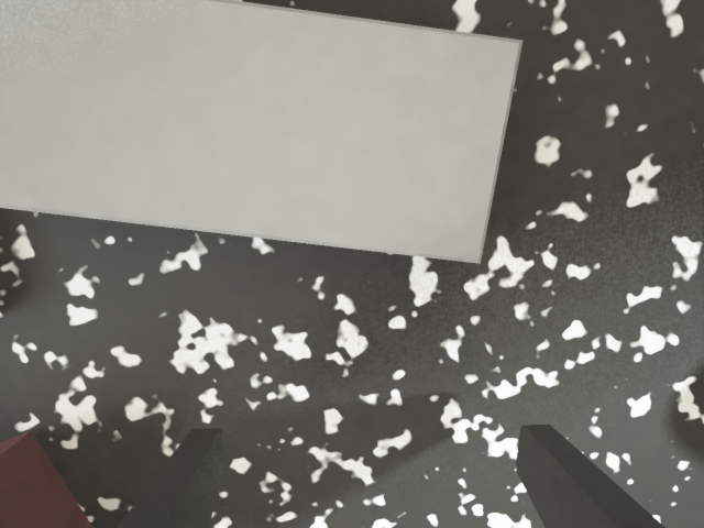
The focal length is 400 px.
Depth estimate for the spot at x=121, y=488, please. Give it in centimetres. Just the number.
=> 13.4
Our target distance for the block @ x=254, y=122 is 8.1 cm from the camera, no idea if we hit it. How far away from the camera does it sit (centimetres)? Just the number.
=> 8.6
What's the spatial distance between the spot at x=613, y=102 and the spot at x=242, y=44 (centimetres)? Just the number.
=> 9.8
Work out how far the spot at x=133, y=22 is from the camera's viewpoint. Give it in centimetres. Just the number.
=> 8.2
